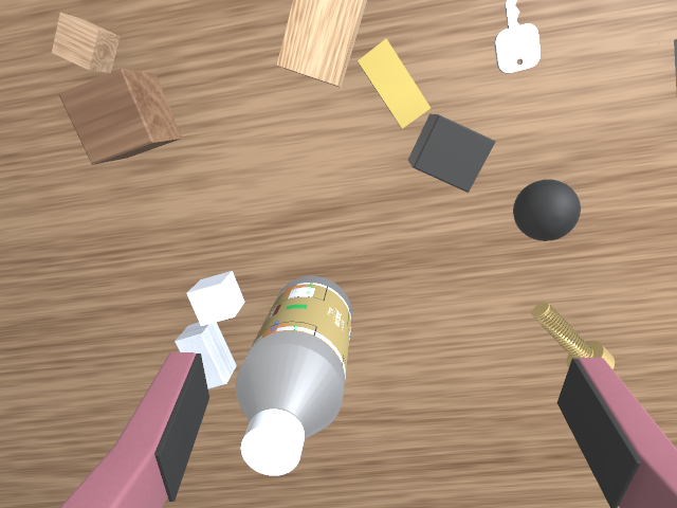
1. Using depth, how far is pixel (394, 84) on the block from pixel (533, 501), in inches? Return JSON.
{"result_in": 15.2}
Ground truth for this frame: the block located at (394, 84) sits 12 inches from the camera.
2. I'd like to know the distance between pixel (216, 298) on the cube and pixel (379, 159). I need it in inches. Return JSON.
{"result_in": 6.4}
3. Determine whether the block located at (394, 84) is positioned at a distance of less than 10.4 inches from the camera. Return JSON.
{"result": false}
